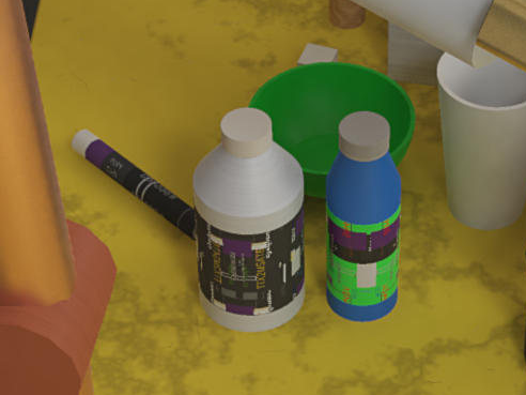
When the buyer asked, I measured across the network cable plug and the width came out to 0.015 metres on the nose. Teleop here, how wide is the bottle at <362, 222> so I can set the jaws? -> 0.04 metres
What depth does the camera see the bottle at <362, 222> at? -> 1.34 metres
